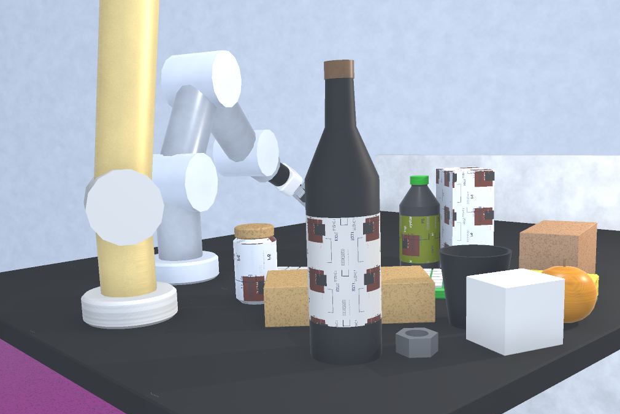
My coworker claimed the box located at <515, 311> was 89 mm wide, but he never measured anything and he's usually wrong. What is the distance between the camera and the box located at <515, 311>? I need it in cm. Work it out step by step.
Real span ≈ 9.9 cm
Endpoints: (466, 312), (563, 312)
Apparent span = 563 - 466 = 97 px
Focal length ≈ 680 px
Distance from the camera = focal length * real span / apparent span = 680 * 9.9 / 97 = 69.4 cm
